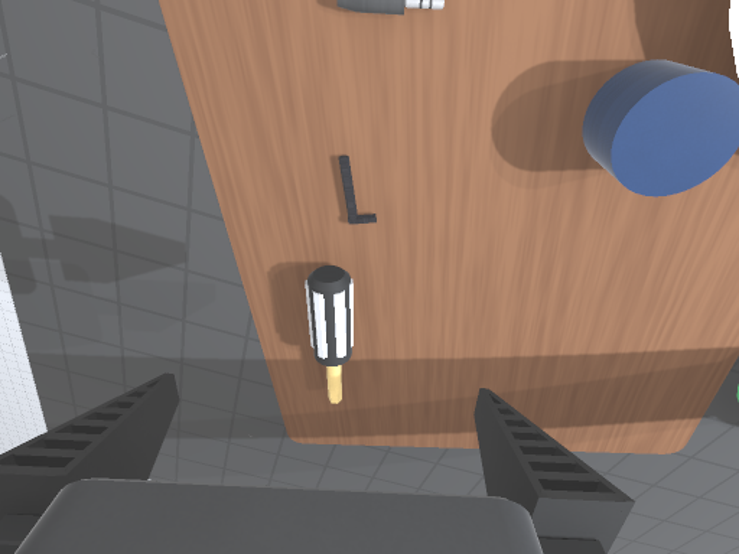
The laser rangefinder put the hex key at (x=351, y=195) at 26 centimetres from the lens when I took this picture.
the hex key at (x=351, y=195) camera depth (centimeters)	26
